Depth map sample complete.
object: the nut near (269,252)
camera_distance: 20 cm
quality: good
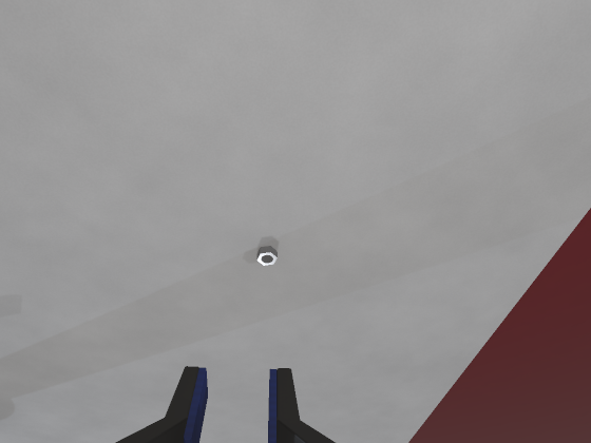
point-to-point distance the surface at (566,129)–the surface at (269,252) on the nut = 14 cm
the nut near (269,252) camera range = 20 cm
